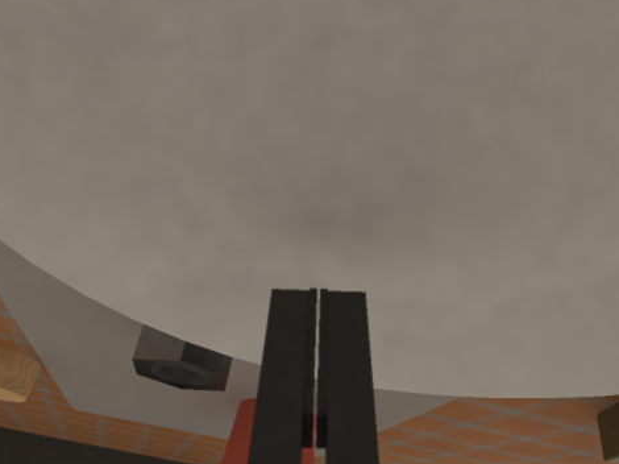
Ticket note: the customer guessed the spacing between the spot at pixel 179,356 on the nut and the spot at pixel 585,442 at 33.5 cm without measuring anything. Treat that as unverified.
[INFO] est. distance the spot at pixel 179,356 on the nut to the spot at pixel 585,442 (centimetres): 24.2
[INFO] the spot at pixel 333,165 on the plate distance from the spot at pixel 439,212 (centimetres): 2.9
